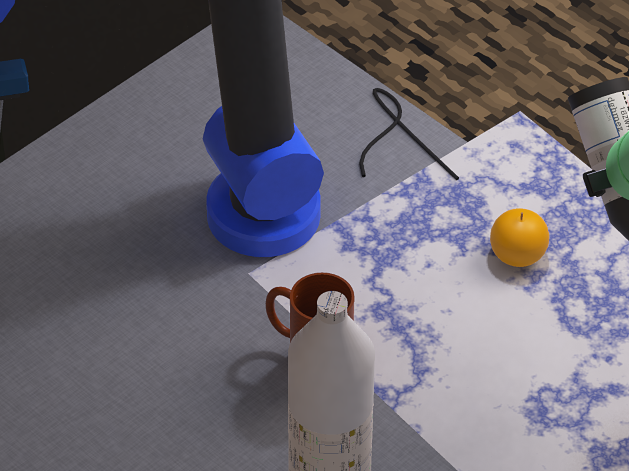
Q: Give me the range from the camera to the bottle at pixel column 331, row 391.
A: About 2.56 metres from the camera.
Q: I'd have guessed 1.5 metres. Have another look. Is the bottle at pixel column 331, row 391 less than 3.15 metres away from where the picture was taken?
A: Yes
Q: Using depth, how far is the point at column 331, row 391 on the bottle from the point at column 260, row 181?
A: approx 0.4 metres
